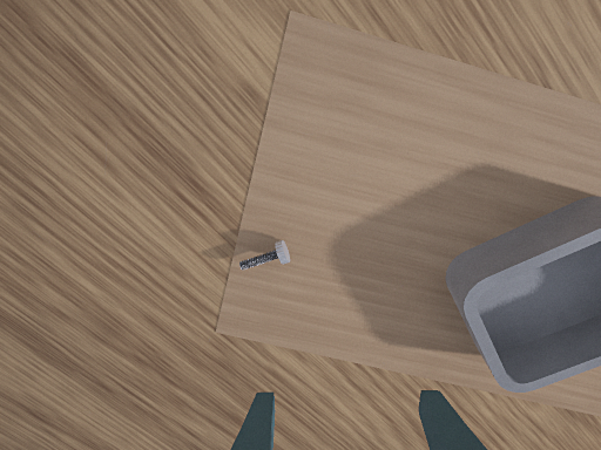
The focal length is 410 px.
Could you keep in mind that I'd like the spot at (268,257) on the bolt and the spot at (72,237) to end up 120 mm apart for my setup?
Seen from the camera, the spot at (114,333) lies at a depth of 285 mm.
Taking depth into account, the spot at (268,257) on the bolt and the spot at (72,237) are 123 mm apart.
